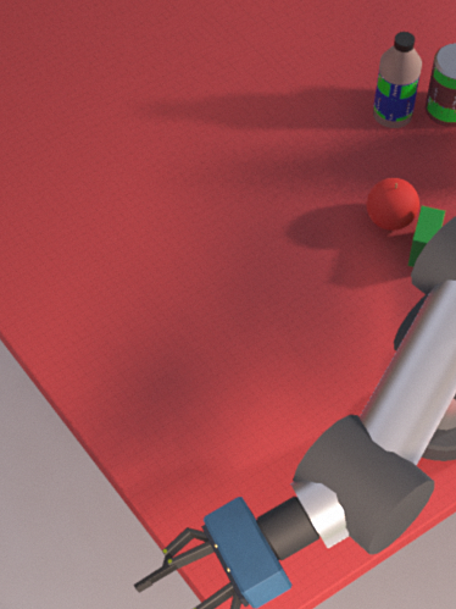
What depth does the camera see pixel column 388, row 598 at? Roughly 8.8 feet.
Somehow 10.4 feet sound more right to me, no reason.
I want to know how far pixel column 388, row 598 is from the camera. 8.8 feet or so.
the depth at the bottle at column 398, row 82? 7.3 feet from the camera.
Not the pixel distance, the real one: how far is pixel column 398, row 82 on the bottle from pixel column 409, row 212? I get 0.7 feet.
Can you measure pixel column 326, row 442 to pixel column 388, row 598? Estimated: 3.7 feet.
